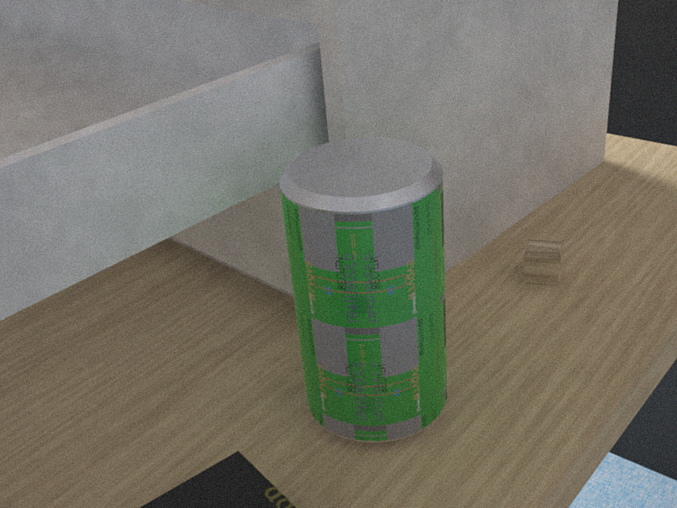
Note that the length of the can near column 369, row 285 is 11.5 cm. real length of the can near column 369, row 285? 11.5 cm
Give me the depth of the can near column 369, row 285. Around 27.8 cm
